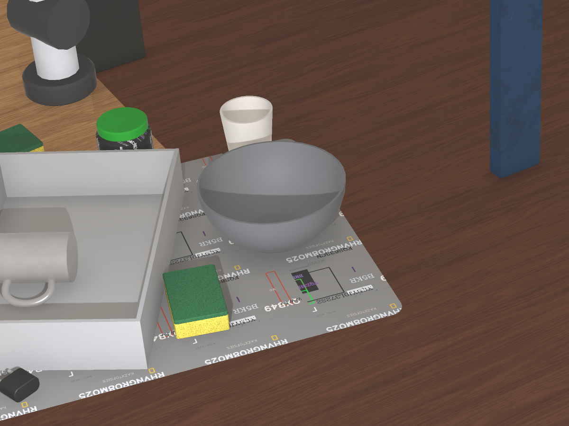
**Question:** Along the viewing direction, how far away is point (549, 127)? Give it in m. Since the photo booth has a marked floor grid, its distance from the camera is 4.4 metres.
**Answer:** 4.4 metres

